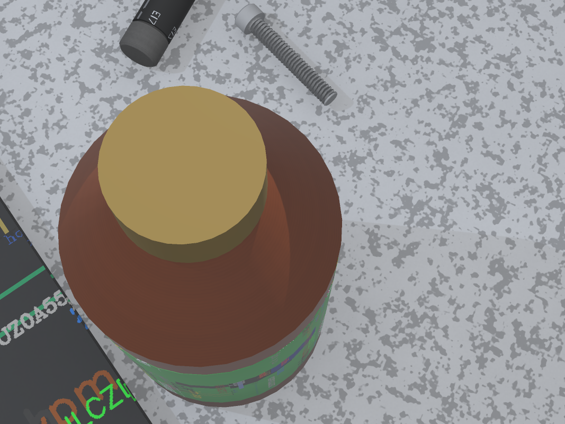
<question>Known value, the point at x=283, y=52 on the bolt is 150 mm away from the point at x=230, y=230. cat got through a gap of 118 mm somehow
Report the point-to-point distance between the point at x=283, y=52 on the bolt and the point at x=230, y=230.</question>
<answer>150 mm</answer>
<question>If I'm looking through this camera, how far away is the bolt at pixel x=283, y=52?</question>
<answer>301 mm</answer>
